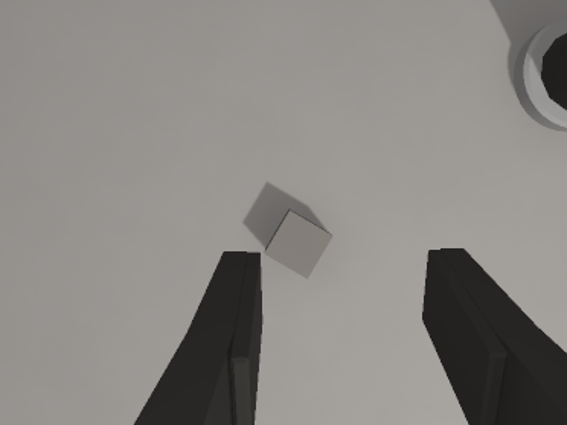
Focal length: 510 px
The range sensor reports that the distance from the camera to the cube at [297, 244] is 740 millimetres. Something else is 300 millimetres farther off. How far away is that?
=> 1040 millimetres
